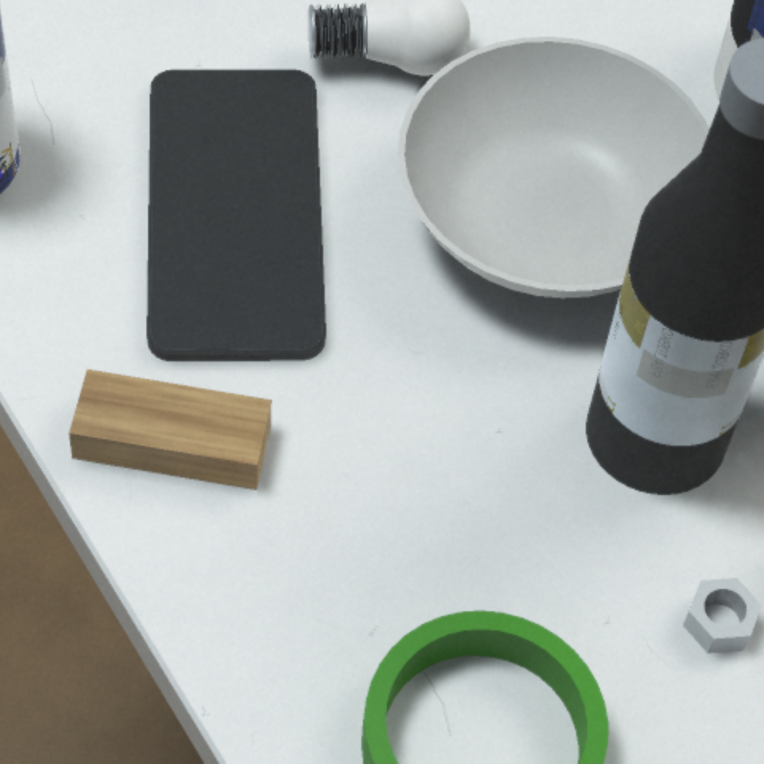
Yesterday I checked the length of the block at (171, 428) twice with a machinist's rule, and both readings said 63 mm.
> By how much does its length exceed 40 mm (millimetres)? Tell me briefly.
It works out to 23 mm.
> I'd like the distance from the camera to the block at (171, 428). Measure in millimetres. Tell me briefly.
679 mm.
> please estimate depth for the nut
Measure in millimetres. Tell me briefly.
666 mm.
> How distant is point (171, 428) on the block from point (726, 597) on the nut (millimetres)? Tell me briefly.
It comes to 185 mm.
